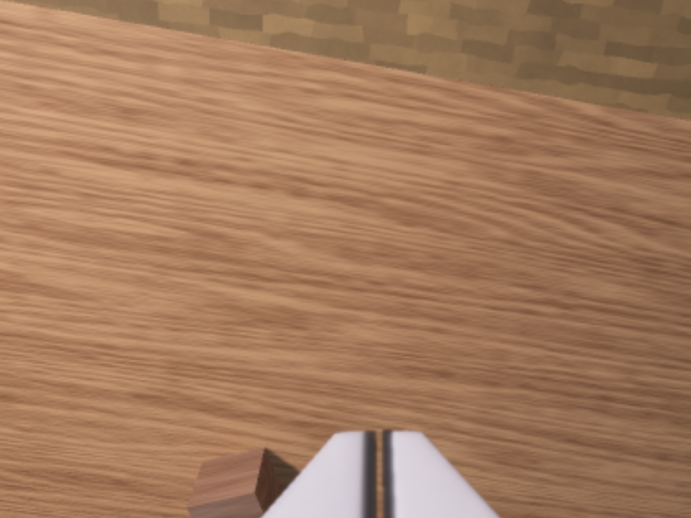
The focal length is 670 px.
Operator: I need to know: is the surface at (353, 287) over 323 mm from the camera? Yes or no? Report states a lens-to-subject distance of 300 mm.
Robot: no
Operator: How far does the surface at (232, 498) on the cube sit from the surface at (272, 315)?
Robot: around 86 mm
